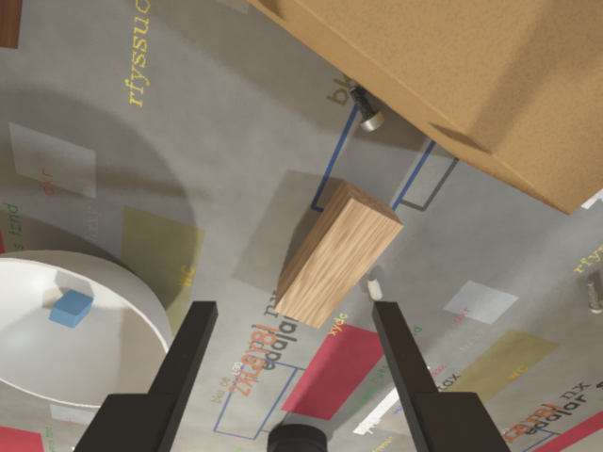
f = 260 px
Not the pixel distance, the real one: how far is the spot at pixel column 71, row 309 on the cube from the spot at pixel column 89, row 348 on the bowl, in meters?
0.064

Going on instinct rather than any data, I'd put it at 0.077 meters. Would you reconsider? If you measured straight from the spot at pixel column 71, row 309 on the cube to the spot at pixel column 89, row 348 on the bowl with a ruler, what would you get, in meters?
0.064

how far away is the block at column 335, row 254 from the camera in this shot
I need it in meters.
0.195

